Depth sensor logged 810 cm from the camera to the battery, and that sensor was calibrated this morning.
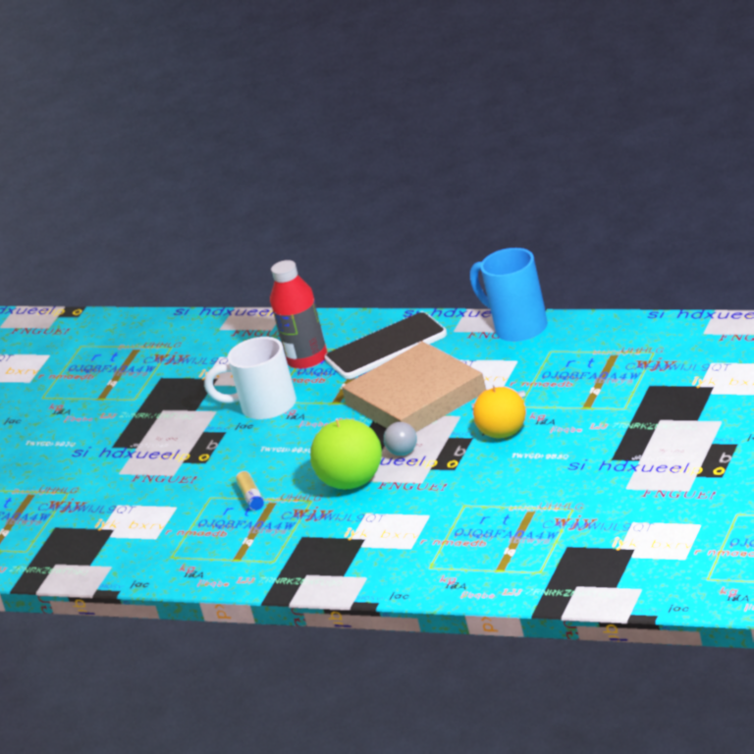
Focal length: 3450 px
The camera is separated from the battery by 810 cm.
